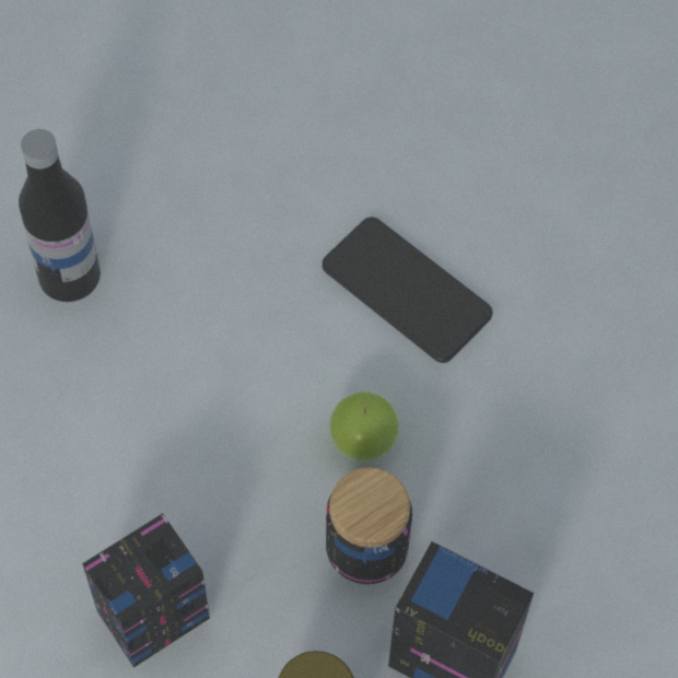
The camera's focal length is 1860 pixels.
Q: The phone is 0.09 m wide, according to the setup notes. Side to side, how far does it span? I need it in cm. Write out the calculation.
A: Actual size ≈ 9.0 cm (from the question)
So the width is 9.0 cm.
